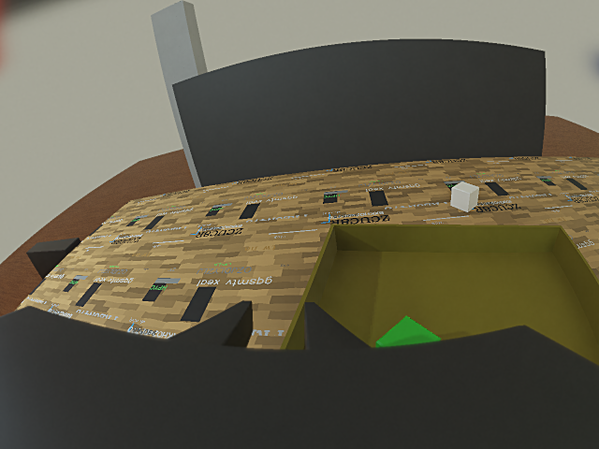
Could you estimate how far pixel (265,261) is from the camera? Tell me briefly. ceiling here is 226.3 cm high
26.3 cm, roughly.
